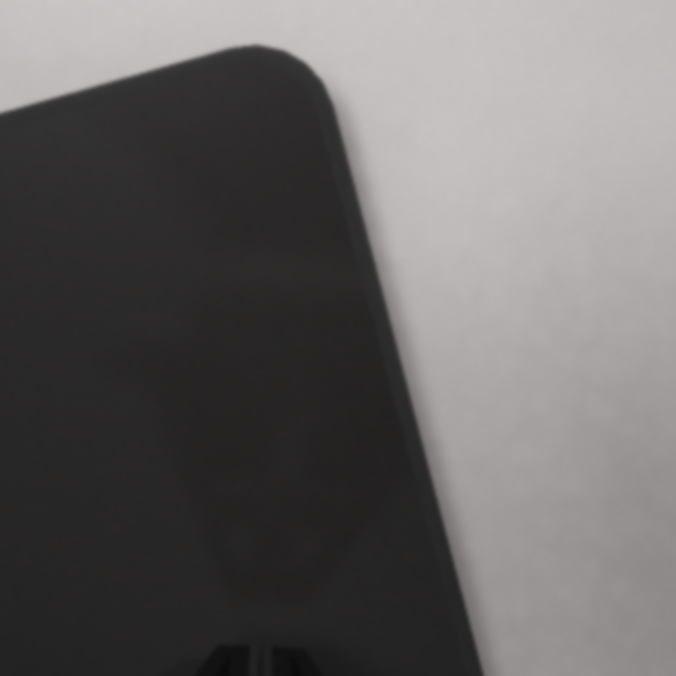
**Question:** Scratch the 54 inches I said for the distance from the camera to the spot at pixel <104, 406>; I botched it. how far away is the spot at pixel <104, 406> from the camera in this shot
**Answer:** 4.8 inches

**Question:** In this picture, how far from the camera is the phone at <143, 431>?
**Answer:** 4.8 inches

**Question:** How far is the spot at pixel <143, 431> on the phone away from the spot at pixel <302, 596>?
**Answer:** 1.1 inches

